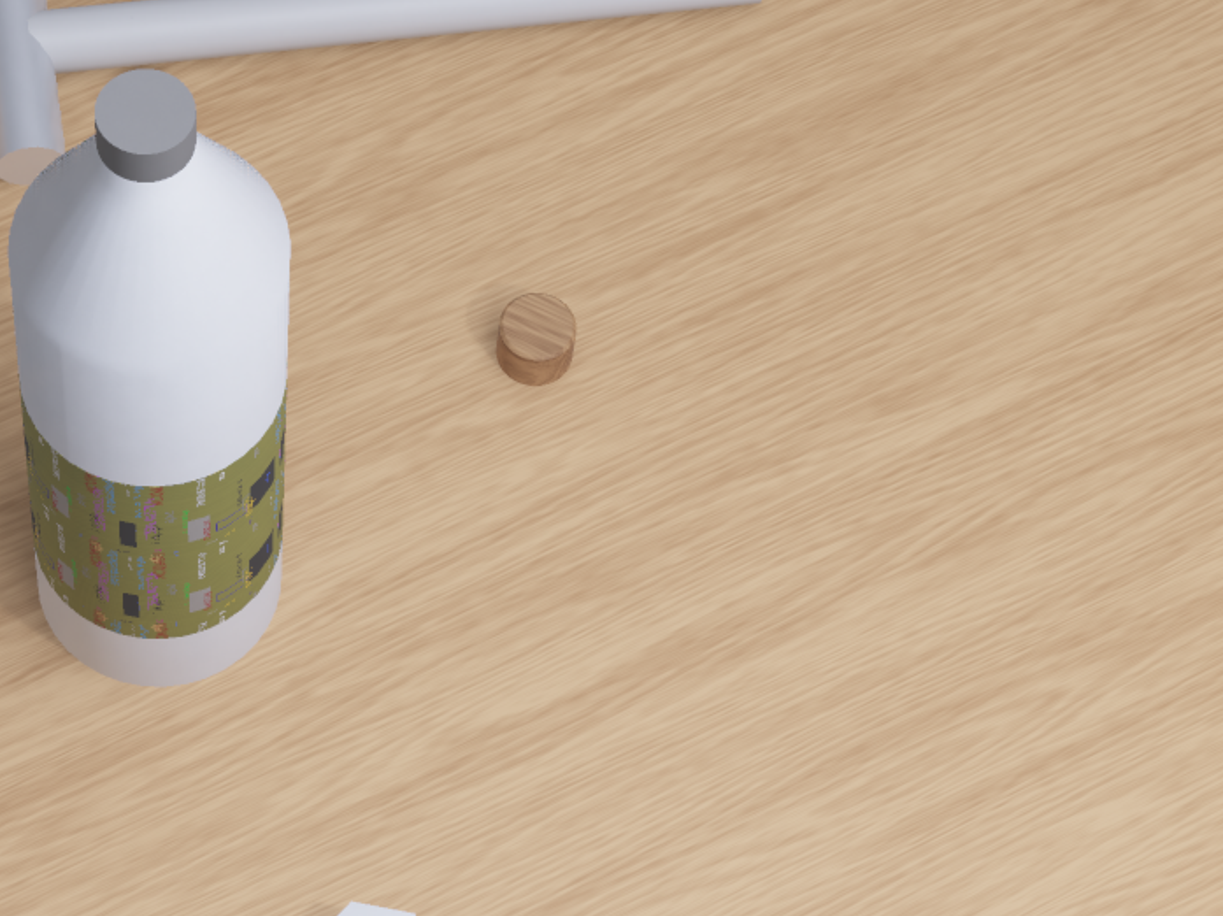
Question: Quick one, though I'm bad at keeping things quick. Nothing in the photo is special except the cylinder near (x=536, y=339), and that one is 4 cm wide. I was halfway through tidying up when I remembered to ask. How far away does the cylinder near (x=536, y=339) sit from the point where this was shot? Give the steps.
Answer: Physical span ≈ 4.0 cm (your figure)
Edge pixels: (499, 335), (574, 343)
Span in pixels = √((574 - 499)² + (343 - 335)²) = 75 px
Focal length ≈ 4140 px
Distance = focal length × physical span / span in pixels = 4140 × 4.0 / 75 = 220.8 cm
